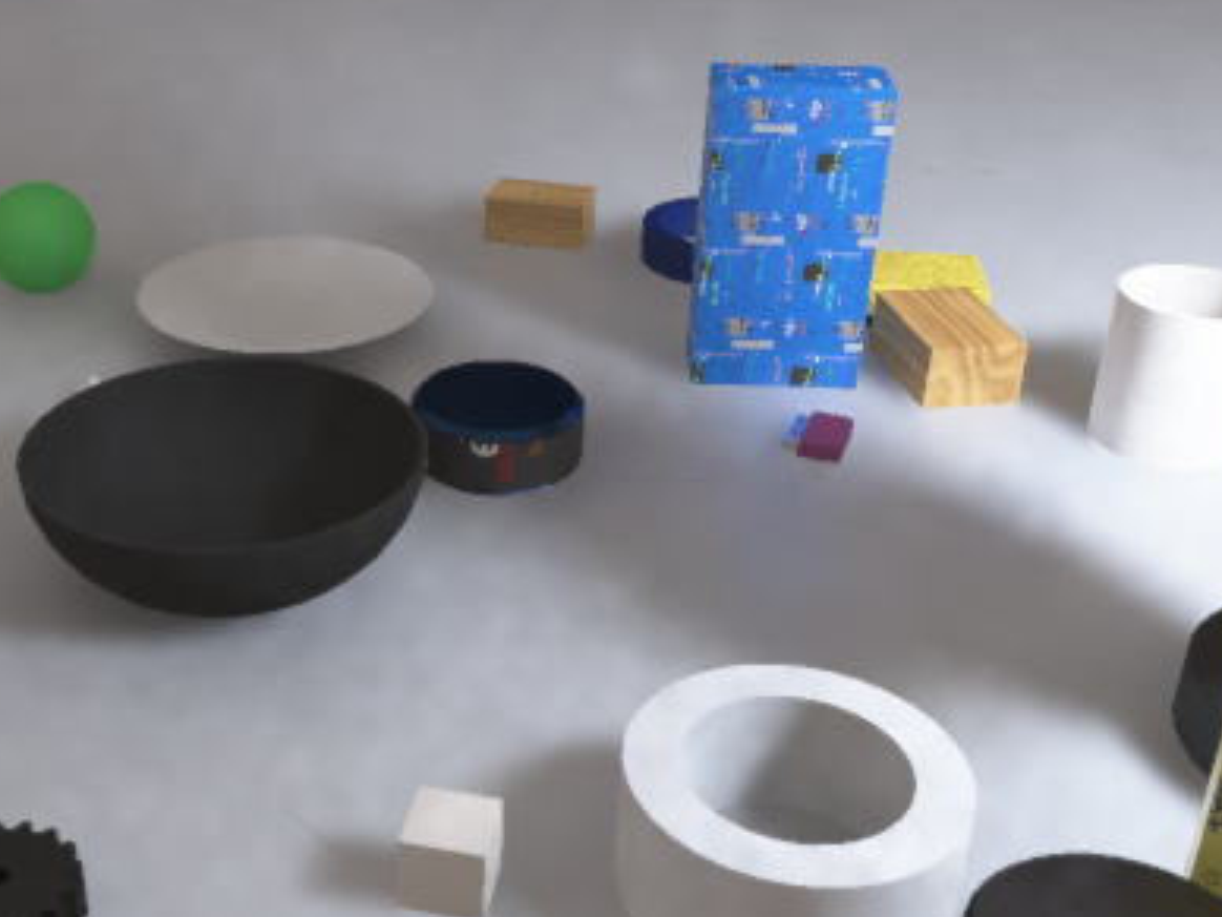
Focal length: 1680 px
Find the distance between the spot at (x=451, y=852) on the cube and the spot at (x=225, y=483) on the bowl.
roughly 290 millimeters

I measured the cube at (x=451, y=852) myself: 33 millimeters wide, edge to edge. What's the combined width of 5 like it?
165 millimeters

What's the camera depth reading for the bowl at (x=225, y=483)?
roughly 799 millimeters

